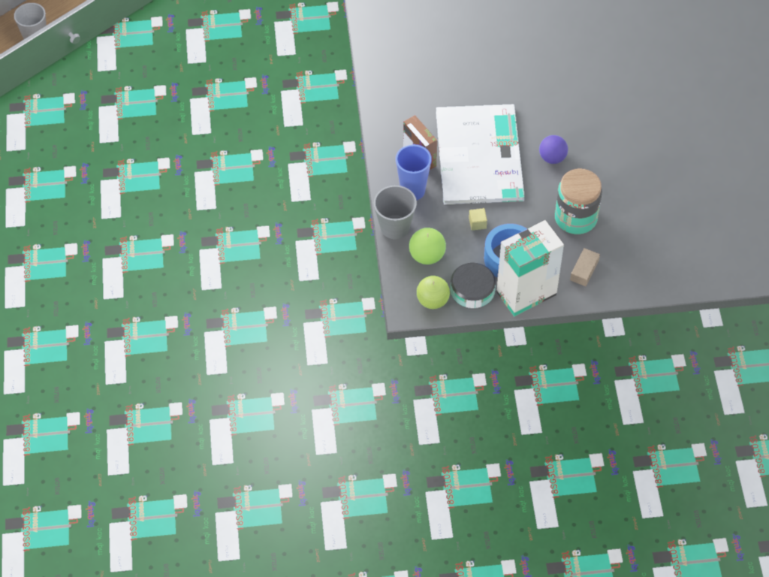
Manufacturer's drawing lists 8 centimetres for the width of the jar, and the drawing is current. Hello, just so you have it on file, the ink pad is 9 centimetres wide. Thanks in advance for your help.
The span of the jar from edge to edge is 8 centimetres.
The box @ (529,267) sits 312 centimetres from the camera.
